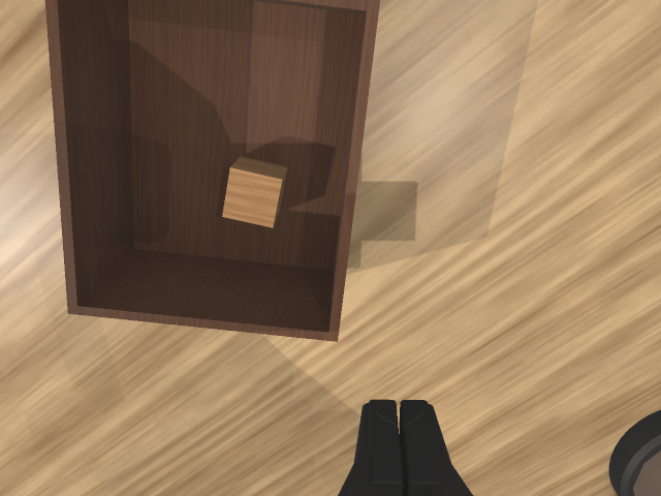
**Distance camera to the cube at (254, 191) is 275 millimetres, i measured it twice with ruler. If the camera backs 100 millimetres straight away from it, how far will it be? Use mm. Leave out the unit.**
375

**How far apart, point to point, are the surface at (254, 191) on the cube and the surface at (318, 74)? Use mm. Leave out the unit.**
65

